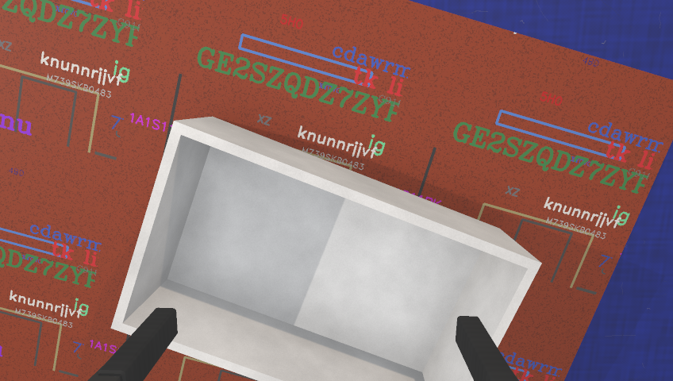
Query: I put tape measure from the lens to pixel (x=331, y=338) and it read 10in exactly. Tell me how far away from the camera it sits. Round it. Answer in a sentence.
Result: The depth is 10in.
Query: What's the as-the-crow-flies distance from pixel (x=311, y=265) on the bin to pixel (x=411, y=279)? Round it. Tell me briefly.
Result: 2in
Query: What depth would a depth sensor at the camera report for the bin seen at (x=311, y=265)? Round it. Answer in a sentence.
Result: The camera is 10in from the bin seen at (x=311, y=265).
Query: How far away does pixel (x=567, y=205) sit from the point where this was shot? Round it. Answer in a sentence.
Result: It's 9in away.
